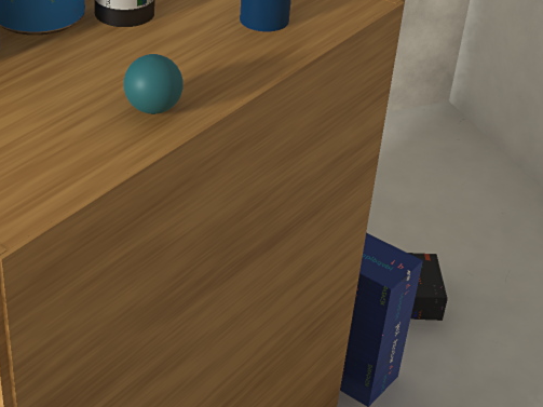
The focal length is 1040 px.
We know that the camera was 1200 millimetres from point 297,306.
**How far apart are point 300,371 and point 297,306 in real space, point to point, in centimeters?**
13.2 cm

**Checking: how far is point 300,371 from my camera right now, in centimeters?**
129.5 cm

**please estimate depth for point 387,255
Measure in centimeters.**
144.4 cm

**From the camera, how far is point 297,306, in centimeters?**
120 cm

